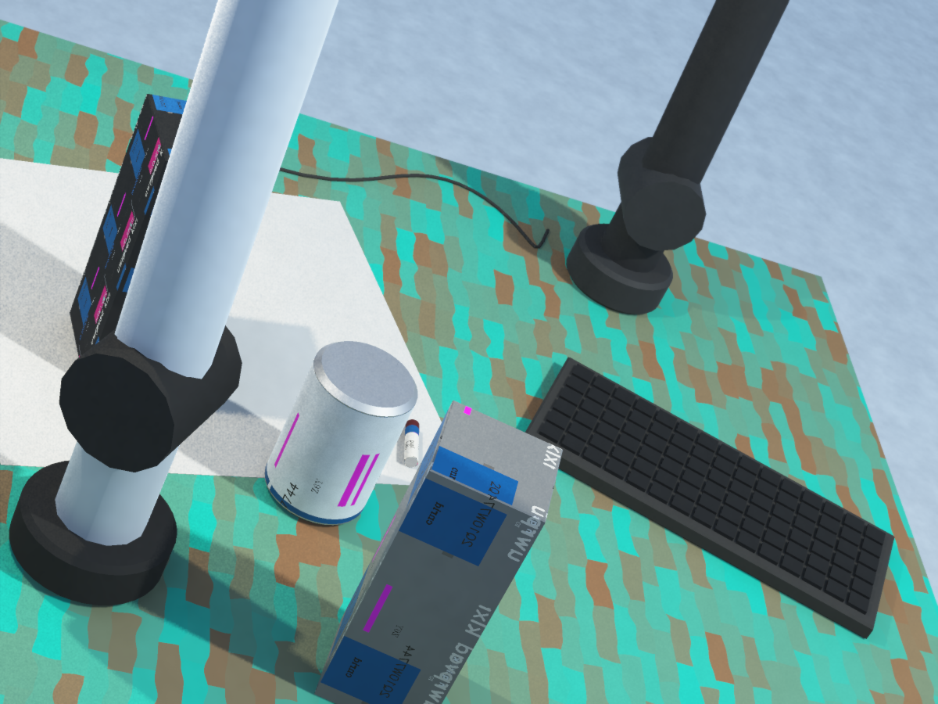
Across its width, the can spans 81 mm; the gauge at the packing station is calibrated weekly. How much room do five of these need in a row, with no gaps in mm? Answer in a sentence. It works out to 405 mm.
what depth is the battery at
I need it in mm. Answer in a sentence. It's 1616 mm away.
